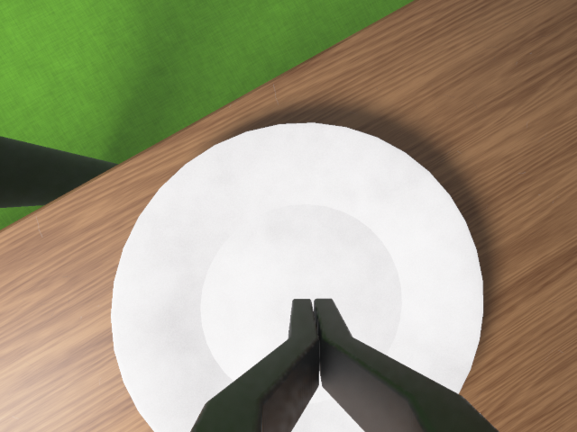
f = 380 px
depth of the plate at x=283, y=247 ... 26 centimeters
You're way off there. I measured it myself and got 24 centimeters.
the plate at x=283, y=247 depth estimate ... 24 centimeters
